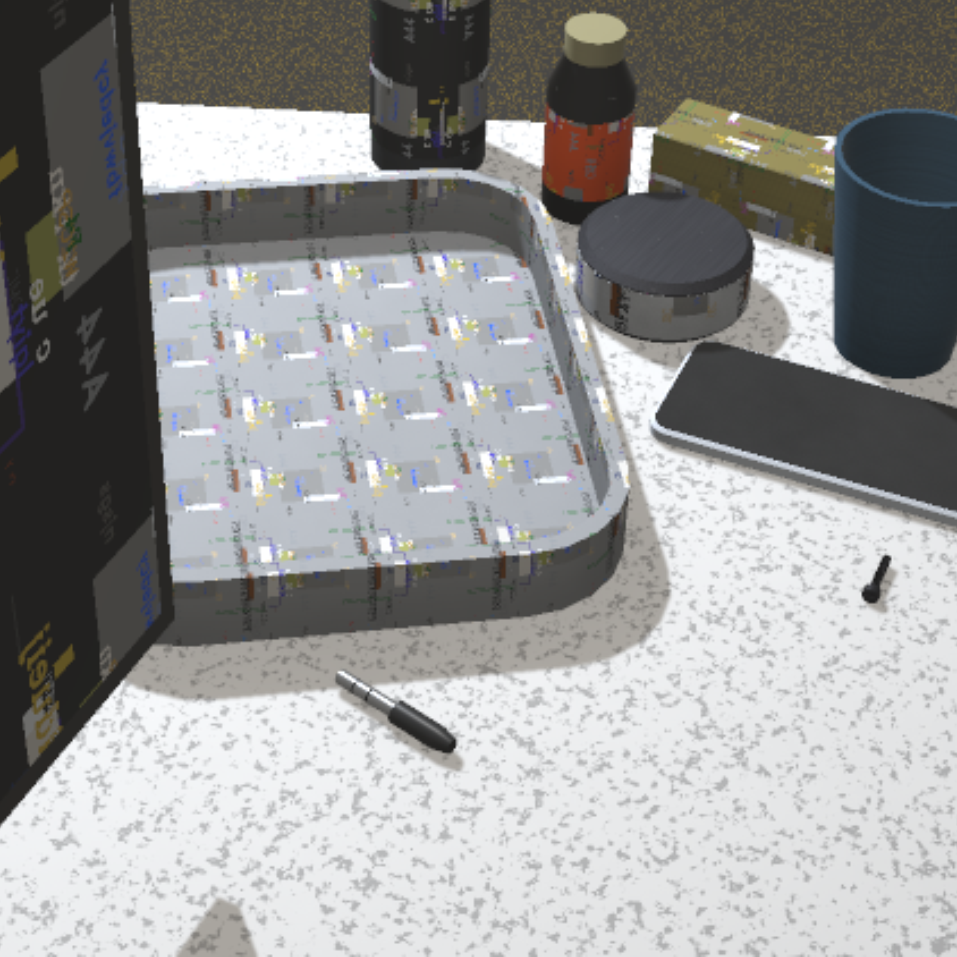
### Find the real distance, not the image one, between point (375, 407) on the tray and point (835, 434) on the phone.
around 0.207 meters

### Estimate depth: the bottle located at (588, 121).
around 1.131 meters

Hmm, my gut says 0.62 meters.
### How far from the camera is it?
around 1.131 meters

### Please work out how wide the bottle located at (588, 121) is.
around 0.044 meters

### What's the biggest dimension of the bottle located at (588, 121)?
around 0.103 meters

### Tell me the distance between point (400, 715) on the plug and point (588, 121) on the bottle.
around 0.362 meters

